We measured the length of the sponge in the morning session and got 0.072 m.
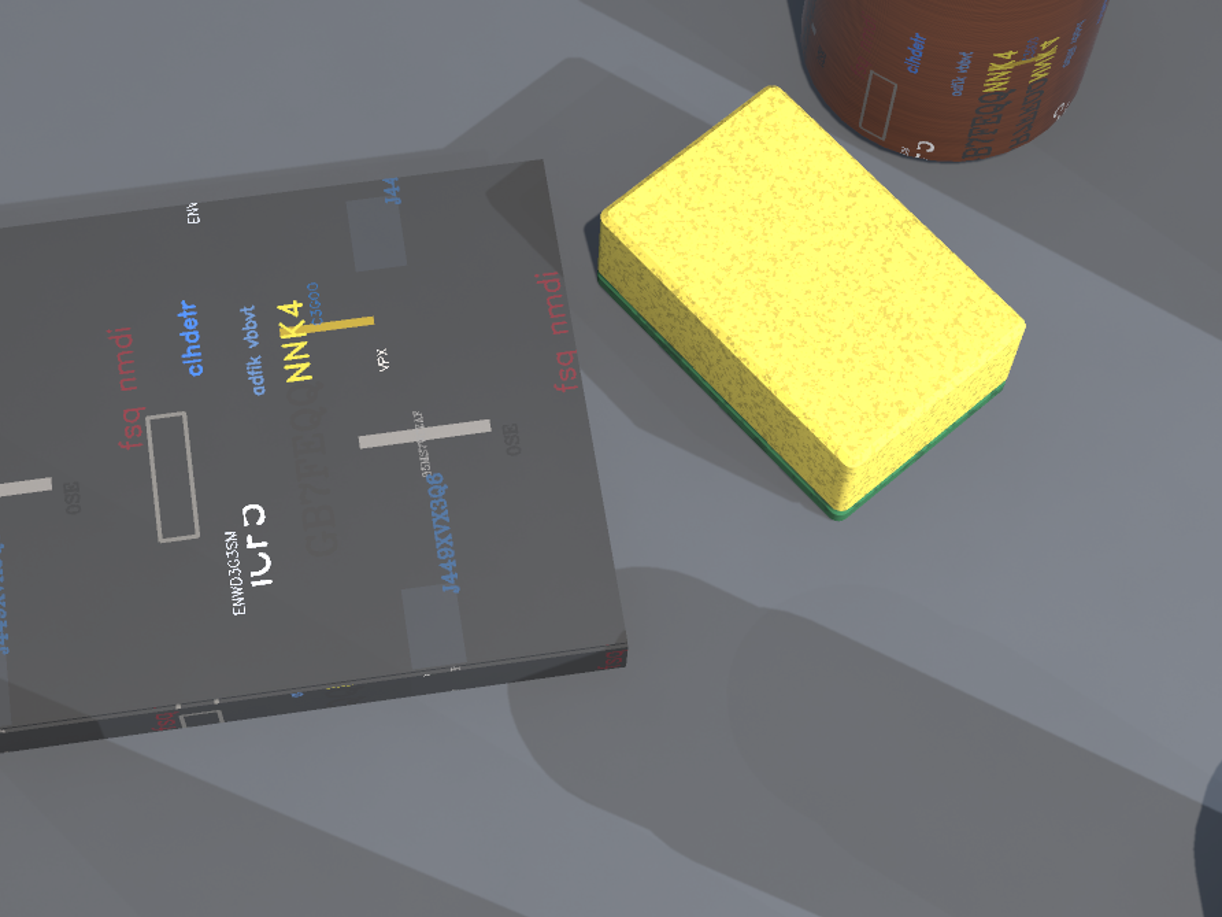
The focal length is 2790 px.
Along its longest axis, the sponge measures 0.072 m.
